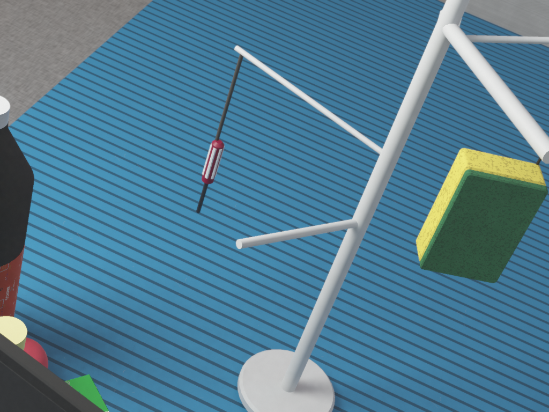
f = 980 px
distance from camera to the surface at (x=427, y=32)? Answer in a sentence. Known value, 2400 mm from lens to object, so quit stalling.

That's 2400 mm.

